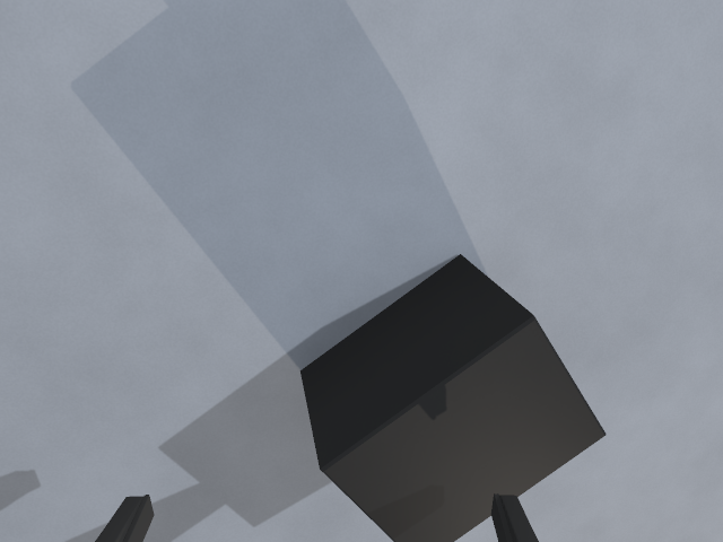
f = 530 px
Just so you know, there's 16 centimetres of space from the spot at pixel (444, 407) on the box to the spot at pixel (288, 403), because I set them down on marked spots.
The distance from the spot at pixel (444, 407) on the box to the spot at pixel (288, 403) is 16 centimetres.
